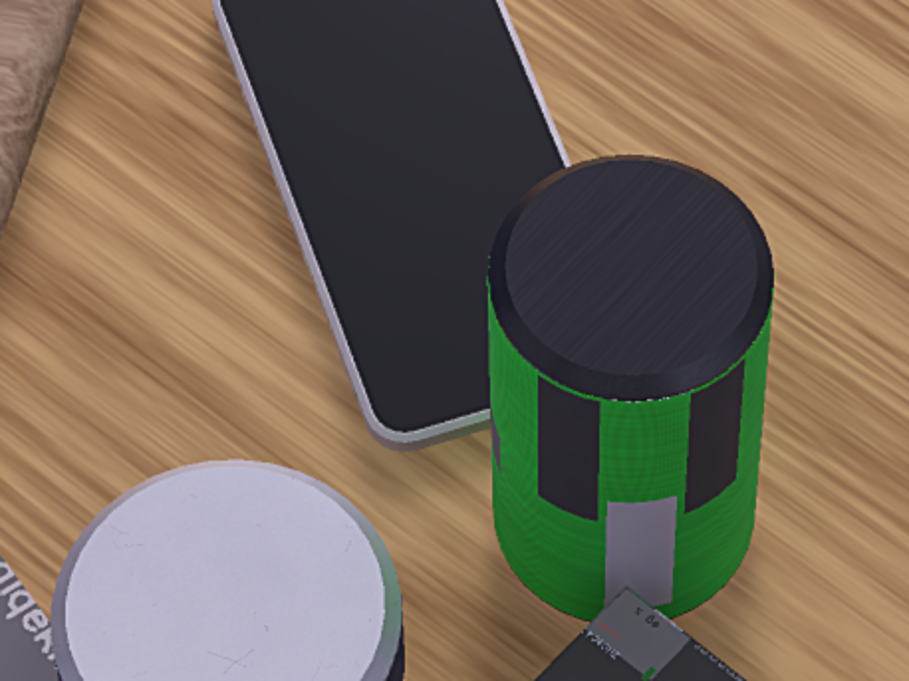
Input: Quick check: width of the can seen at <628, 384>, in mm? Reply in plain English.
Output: The true width of the can seen at <628, 384> is 64 mm.
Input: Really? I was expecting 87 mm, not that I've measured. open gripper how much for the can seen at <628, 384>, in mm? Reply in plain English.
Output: For the can seen at <628, 384>, the width is 64 mm.
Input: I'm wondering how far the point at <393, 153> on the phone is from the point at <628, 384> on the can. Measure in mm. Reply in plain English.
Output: The direct distance between the point at <628, 384> on the can and the point at <393, 153> on the phone works out to 185 mm.
